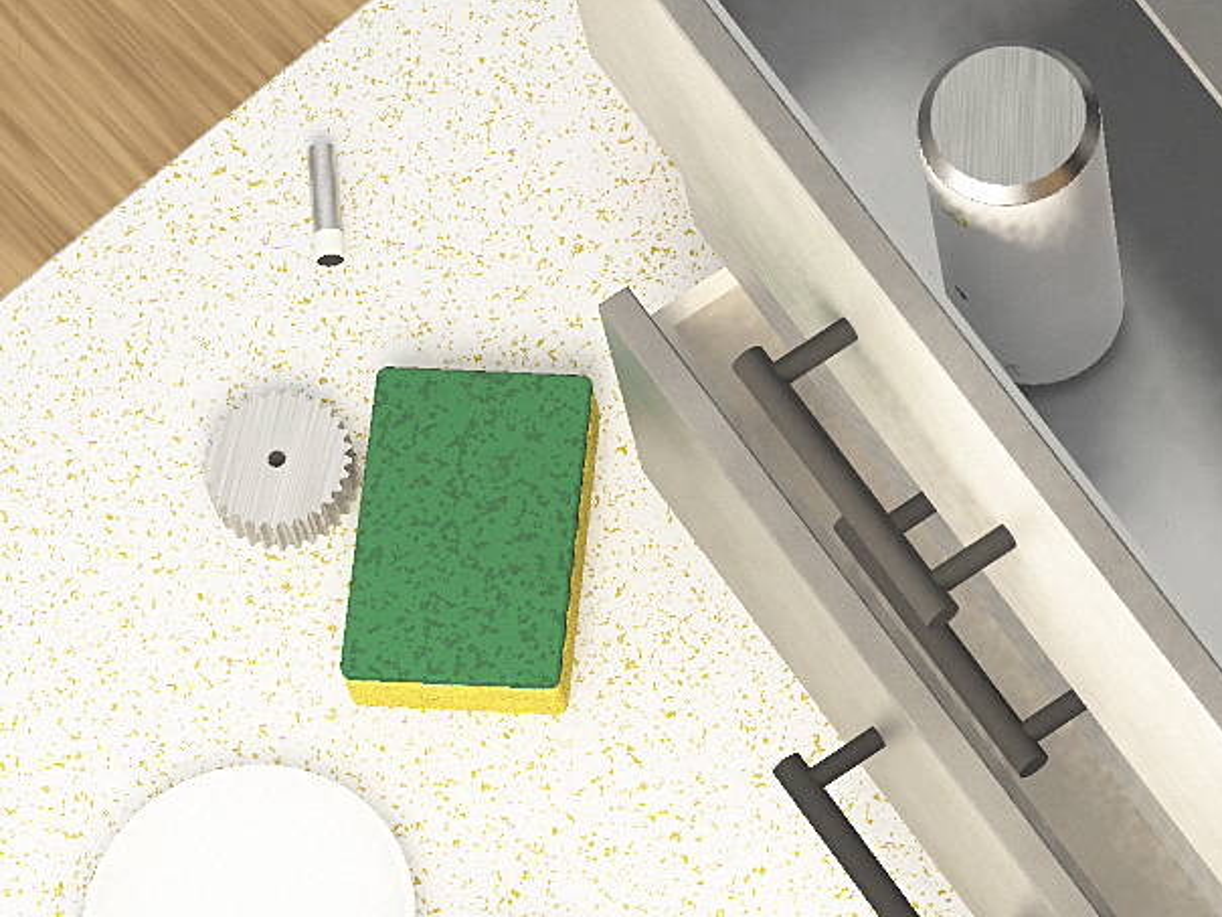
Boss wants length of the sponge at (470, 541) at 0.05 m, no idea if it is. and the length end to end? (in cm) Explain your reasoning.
Depth ≈ 260.6 cm
Edges: (451, 709), (489, 371)
Apparent span = √((489 - 451)² + (709 - 371)²) = 340 px
Focal length ≈ 7650 px
True span = depth × apparent span / focal length = 260.6 × 340 / 7650 = 11.6 cm
